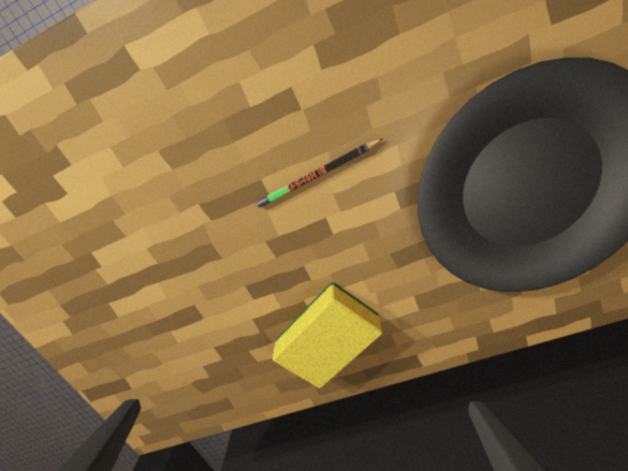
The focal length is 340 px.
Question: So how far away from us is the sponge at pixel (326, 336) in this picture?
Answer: Depth: 37.5 cm.

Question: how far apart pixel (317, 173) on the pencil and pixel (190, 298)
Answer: Roughly 21.3 cm in a straight line.

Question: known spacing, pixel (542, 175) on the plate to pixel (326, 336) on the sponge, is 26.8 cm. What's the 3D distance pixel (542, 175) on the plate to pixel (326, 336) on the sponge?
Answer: 26.8 cm

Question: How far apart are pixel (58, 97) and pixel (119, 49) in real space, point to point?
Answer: It comes to 7.6 cm.

